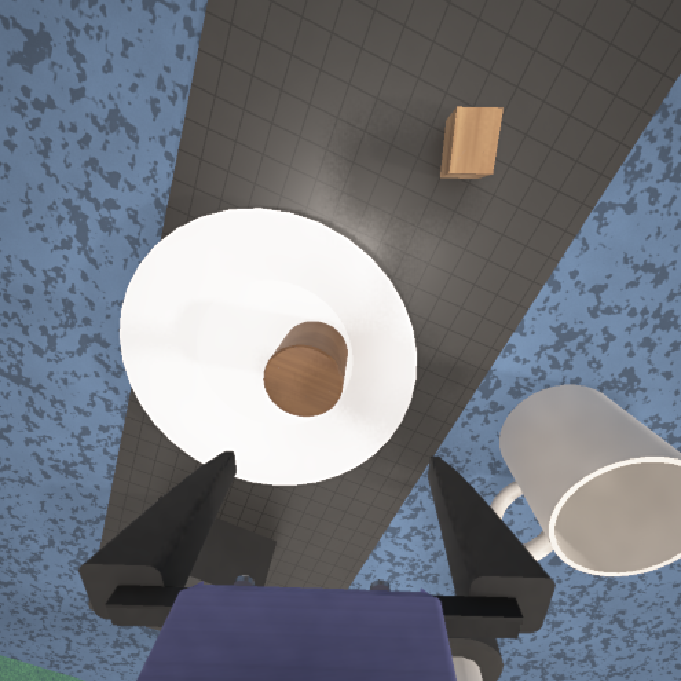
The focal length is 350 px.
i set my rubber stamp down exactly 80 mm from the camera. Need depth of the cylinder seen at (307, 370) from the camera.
Looks like 181 mm.
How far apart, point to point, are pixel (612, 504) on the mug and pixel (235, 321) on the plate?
My estimate is 273 mm.
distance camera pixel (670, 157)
Its depth is about 180 mm.
